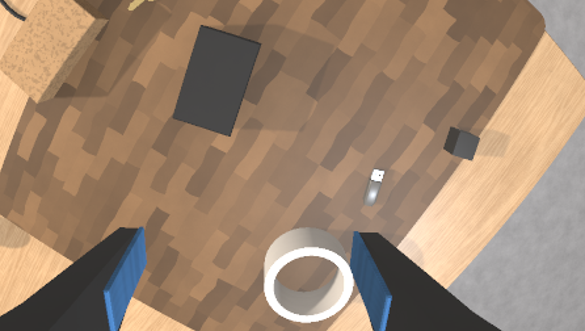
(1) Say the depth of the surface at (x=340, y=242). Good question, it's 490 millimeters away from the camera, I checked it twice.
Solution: 490 millimeters
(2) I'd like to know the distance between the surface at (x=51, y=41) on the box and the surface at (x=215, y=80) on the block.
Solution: 169 millimeters
